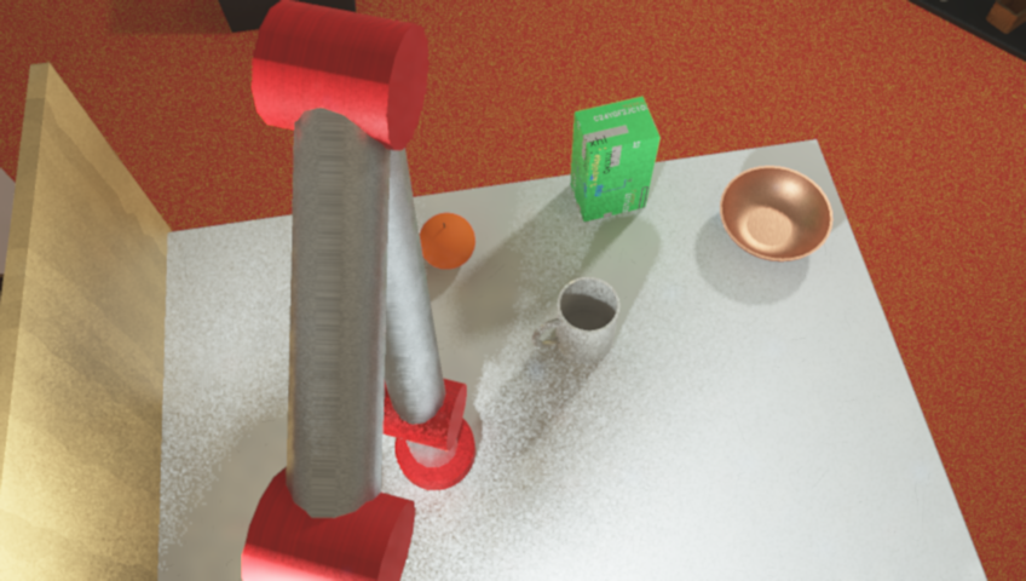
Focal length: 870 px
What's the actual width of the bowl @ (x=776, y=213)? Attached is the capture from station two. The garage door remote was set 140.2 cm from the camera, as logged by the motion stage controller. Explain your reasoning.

Distance from the camera ≈ 120.0 cm
Edge pixels: (720, 213), (831, 213)
Span in pixels = 831 − 720 = 111 px
Real span = distance from the camera × span in pixels / focal length = 120.0 × 111 / 870 = 15.3 cm
